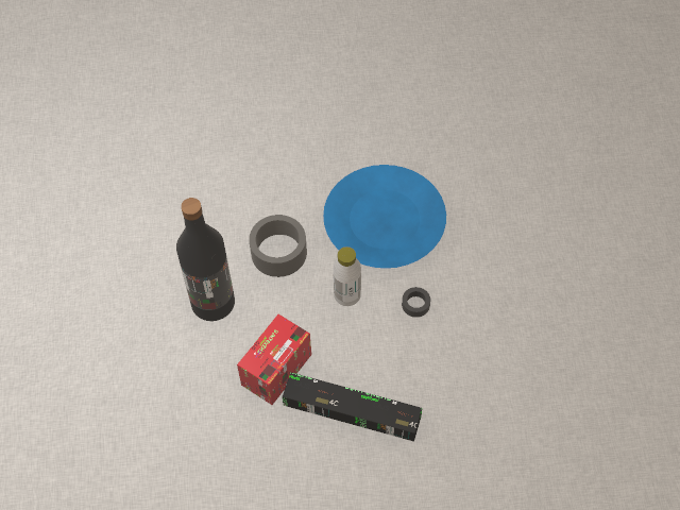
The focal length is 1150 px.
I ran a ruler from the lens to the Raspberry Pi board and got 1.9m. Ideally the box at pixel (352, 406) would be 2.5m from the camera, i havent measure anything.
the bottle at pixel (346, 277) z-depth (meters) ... 1.89
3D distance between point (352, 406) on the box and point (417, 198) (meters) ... 0.44
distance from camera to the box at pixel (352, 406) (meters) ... 1.84
